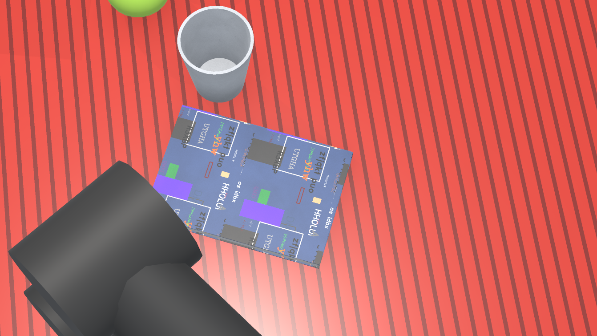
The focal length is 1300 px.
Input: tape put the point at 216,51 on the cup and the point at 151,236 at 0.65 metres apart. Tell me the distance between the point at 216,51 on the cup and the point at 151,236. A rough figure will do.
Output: You said it's 0.65 metres.
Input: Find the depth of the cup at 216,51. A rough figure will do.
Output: Depth: 1.56 metres.
